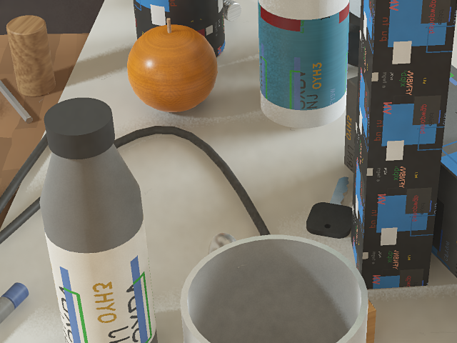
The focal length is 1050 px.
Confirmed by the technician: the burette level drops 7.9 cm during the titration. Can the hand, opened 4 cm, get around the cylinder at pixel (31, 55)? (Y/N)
Y

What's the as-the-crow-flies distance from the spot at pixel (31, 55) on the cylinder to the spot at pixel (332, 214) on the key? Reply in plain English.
Measured in 3D, the distance from the spot at pixel (31, 55) on the cylinder to the spot at pixel (332, 214) on the key is 25.1 cm.

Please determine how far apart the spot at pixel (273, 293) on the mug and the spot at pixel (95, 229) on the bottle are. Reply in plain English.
Taking depth into account, the spot at pixel (273, 293) on the mug and the spot at pixel (95, 229) on the bottle are 9.4 cm apart.

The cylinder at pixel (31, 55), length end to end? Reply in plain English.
The overall length of the cylinder at pixel (31, 55) works out to 5.7 cm.

